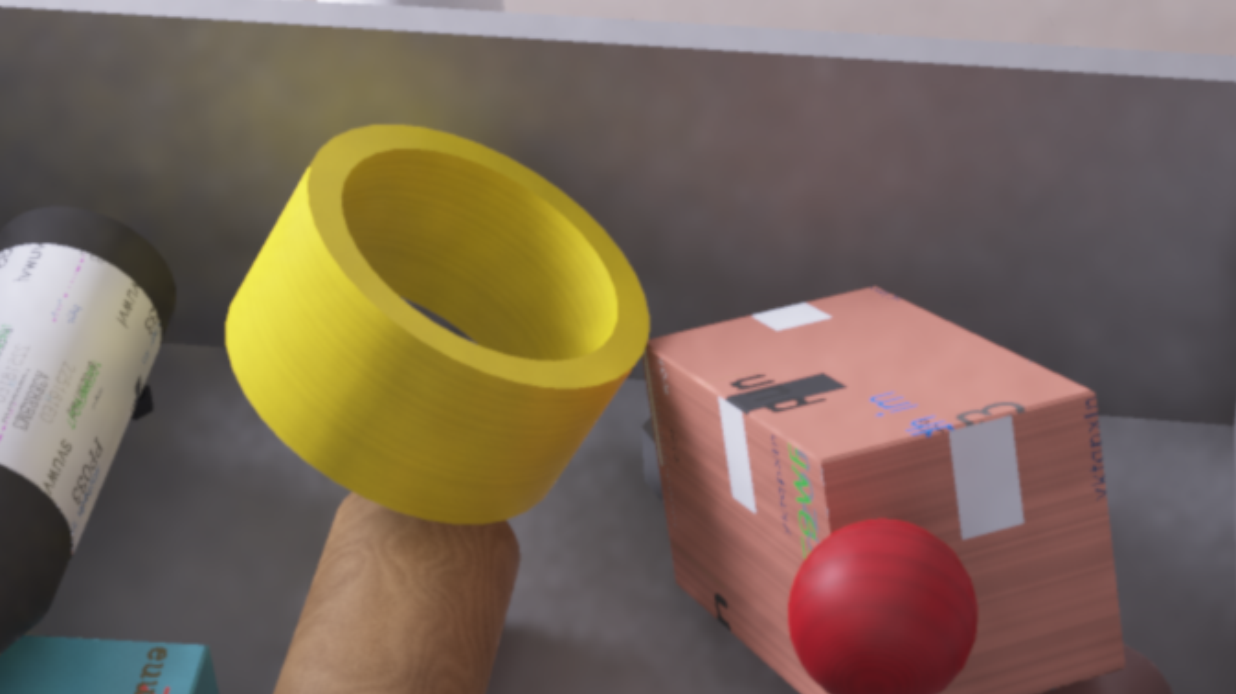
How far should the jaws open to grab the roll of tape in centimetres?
9
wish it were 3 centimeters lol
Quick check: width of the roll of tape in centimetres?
9
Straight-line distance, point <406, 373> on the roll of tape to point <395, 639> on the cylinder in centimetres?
6
